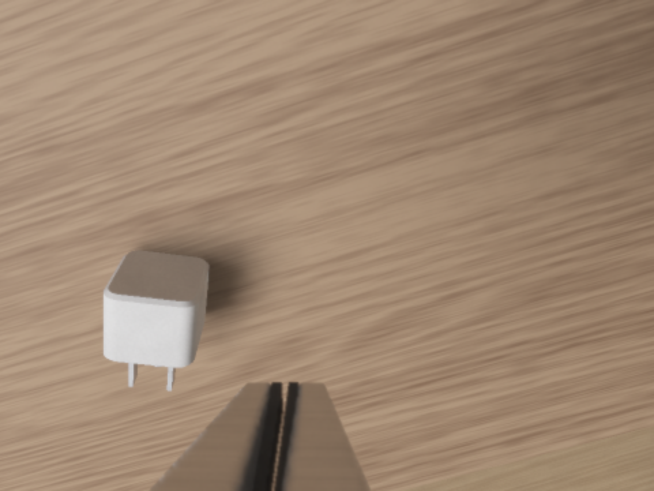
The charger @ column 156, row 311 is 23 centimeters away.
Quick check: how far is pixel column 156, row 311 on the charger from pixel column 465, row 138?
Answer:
It comes to 13.8 centimeters.
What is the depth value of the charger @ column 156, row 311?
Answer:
That's 23 centimeters.
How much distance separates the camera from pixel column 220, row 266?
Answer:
The camera is 26.8 centimeters from pixel column 220, row 266.
